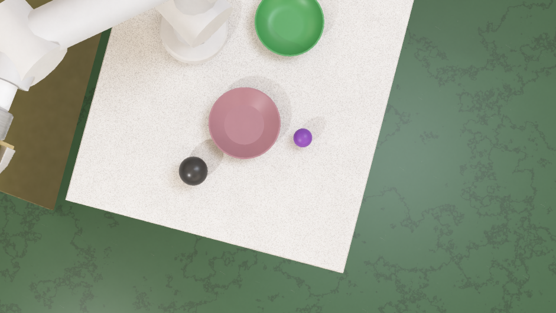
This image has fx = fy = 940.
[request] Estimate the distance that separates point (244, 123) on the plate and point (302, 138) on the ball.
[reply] About 0.12 m, straight-line.
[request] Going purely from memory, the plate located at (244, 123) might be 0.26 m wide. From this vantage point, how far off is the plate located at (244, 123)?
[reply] About 1.84 m from the camera.
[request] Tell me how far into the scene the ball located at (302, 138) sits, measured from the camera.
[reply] It's roughly 1.81 m from the lens.
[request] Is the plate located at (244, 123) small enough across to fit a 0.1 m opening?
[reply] No.
